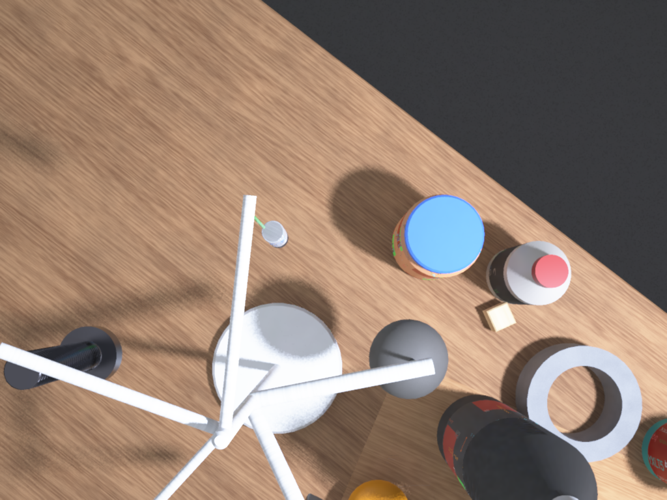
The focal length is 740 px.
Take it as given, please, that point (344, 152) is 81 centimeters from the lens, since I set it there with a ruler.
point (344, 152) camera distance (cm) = 81
